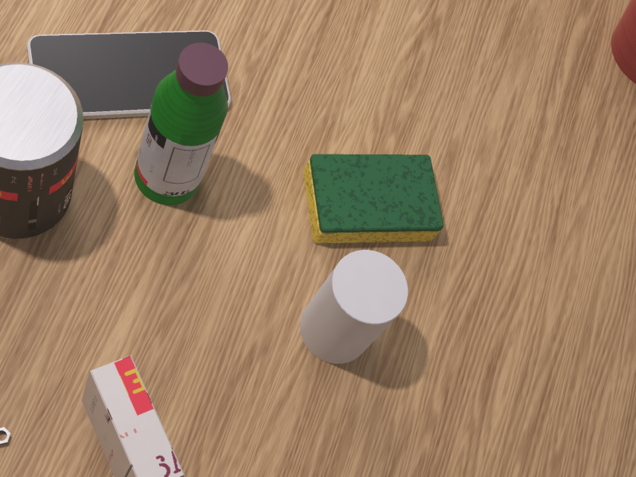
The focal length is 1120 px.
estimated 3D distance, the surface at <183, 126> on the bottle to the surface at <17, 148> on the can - 4 in
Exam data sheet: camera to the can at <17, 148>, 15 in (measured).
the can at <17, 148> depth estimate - 15 in
